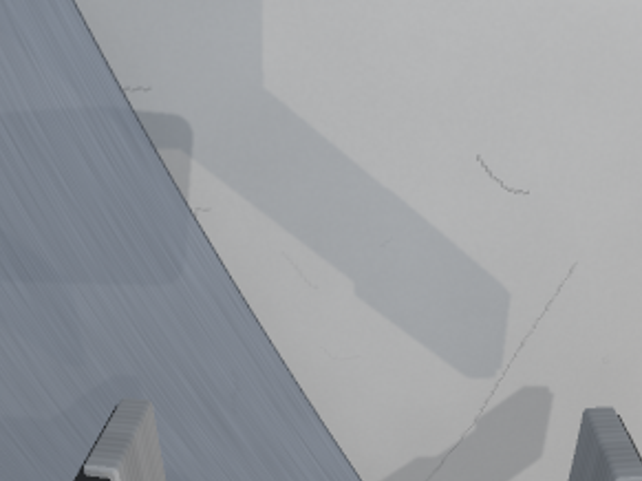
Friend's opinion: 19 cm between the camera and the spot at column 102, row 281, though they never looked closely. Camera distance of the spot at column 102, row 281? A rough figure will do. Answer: Approximately 11 cm.
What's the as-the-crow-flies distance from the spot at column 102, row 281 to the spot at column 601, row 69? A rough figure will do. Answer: Approximately 9 cm.
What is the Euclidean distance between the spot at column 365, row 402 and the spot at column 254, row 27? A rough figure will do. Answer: Approximately 6 cm.
